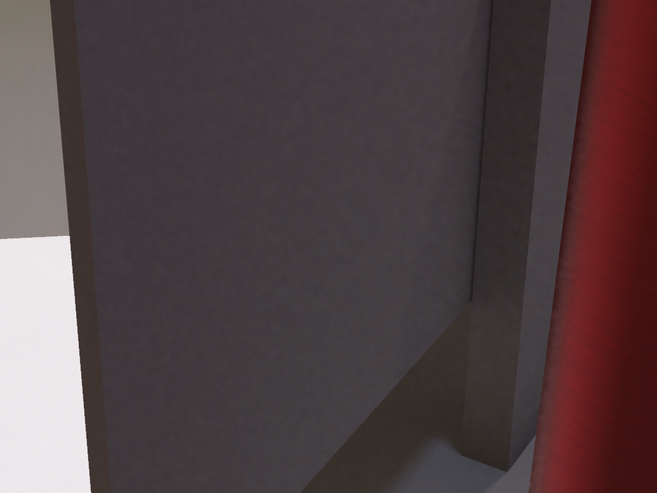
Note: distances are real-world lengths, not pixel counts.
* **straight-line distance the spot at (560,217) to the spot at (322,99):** 0.22 m.
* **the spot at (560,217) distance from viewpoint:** 0.77 m.
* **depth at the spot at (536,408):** 0.82 m.
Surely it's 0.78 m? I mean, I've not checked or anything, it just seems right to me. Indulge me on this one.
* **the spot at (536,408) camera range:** 0.82 m.
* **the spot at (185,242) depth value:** 0.52 m.
